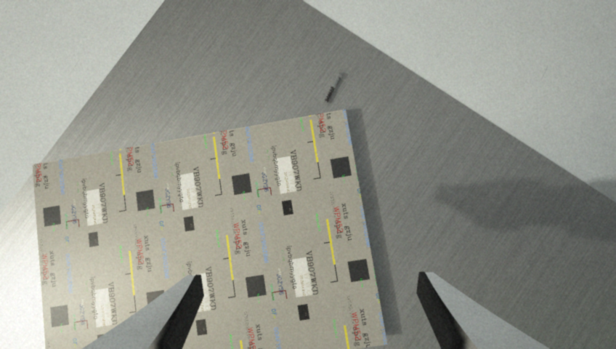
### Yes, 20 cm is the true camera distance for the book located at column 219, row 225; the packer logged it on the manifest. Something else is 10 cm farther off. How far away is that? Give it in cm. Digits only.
30

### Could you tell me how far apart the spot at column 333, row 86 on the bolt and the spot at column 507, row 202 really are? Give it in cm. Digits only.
12.3

